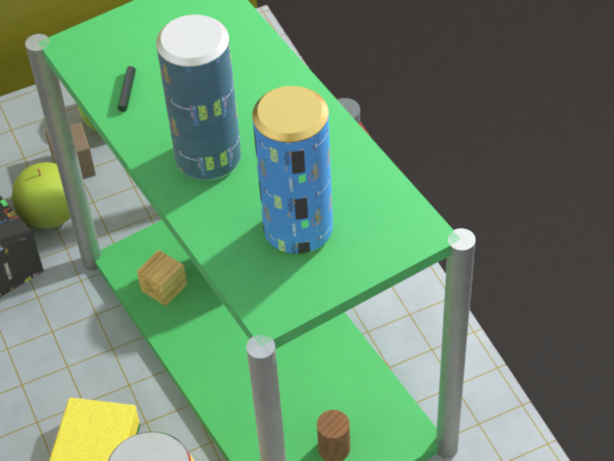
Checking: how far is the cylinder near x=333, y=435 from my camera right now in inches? About 50.9 inches.
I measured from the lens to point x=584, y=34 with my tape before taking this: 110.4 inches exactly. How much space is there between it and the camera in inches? 110.4 inches.
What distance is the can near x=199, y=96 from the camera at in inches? About 42.1 inches.
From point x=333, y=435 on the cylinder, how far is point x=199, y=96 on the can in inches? About 14.7 inches.
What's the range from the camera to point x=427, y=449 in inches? About 52.4 inches.
